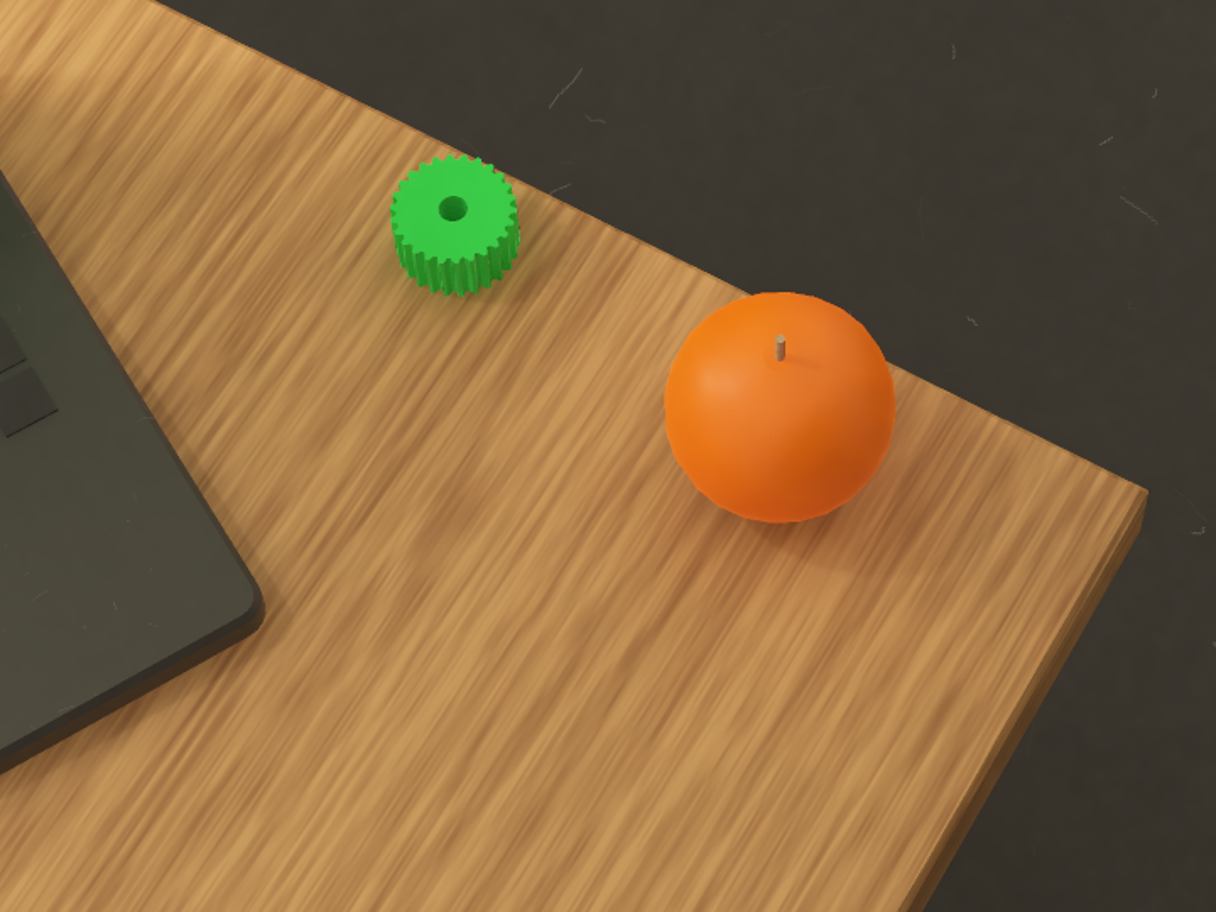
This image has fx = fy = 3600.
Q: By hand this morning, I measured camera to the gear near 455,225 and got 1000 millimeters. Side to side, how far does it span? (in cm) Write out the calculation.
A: Depth = 100.0 cm, as given
Edges: (393, 237), (516, 213)
Apparent size = √((516 - 393)² + (237 - 213)²) = 125 px
Real size = depth × apparent size / focal length = 100.0 × 125 / 3600 = 3.5 cm
